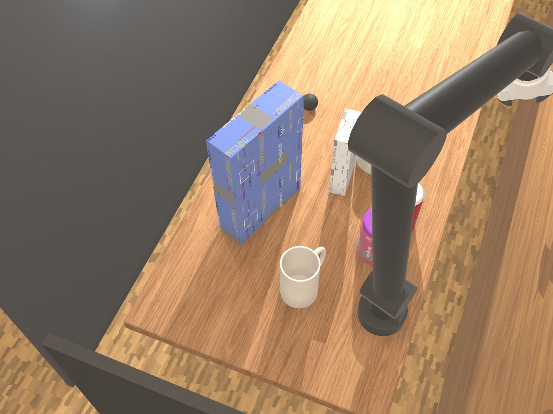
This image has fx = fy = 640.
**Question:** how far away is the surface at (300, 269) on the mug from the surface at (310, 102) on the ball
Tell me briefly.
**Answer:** 43.1 cm or so.

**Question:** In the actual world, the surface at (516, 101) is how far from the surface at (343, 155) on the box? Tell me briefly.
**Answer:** About 154.2 cm apart.

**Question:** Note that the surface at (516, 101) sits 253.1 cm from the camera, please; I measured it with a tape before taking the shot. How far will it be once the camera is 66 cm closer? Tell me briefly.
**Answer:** That comes to 187.1 cm.

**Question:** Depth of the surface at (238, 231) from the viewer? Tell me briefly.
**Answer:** 126.5 cm.

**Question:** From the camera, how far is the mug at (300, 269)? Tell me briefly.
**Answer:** Depth: 124.5 cm.

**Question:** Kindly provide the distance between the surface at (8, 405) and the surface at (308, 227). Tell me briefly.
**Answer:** 115.2 cm

